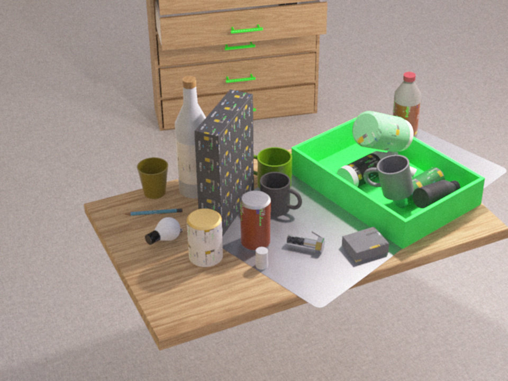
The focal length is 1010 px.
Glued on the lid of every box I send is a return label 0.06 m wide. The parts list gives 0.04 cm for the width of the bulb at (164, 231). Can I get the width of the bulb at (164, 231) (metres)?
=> I think there's been a mix-up: it looks like 0.04 m, not 0.04 cm.
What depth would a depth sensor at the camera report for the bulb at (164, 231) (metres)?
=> 2.23 m
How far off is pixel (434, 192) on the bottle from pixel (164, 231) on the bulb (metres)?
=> 0.61 m
